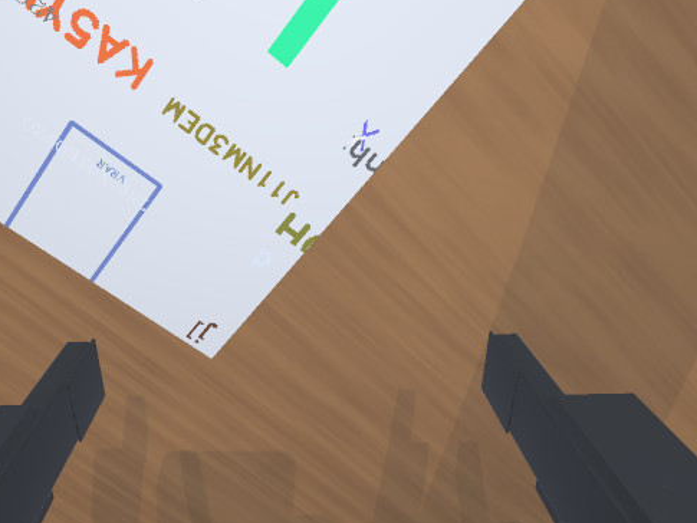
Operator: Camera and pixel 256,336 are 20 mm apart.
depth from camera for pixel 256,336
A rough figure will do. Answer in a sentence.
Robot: Roughly 20 centimeters. The 20 mm figure must have the wrong number or unit.
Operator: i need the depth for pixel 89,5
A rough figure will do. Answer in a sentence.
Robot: The depth is 14 centimeters.
